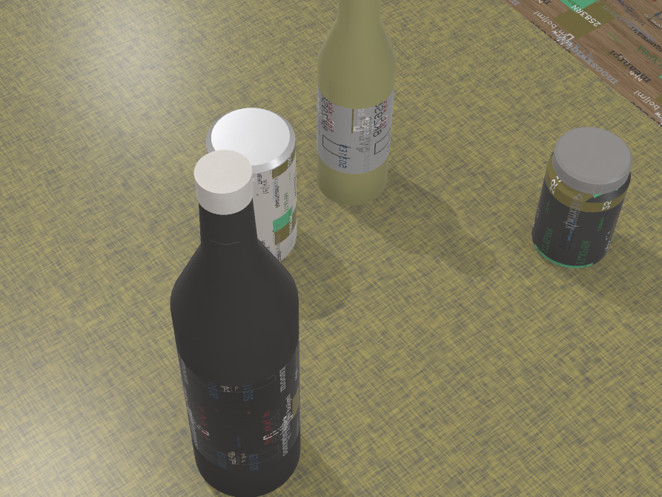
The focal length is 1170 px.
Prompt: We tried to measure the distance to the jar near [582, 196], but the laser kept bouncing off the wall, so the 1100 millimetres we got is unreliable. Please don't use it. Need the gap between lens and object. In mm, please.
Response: 873

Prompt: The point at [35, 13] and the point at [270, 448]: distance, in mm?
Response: 555

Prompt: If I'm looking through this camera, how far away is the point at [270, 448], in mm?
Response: 773

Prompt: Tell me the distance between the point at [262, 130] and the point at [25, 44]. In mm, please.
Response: 344

